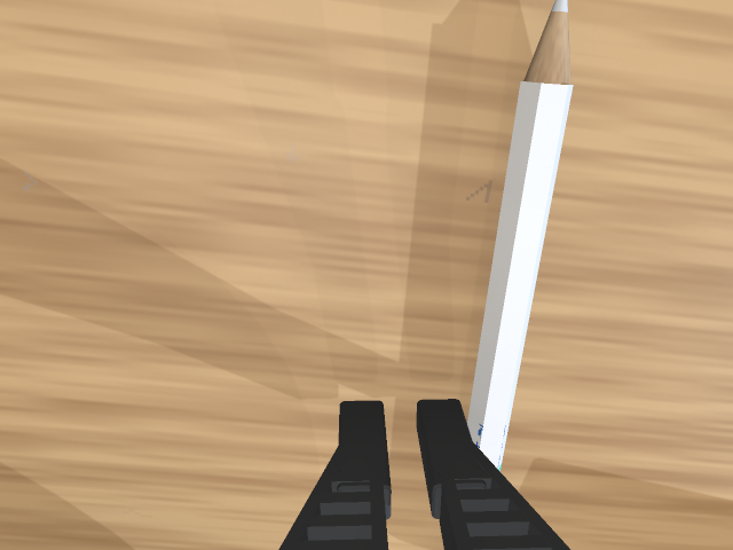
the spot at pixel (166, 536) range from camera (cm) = 14.6
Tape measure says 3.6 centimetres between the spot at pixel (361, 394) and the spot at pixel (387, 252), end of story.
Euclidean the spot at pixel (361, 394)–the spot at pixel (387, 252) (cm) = 3.6
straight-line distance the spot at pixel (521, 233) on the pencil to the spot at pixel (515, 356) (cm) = 2.8
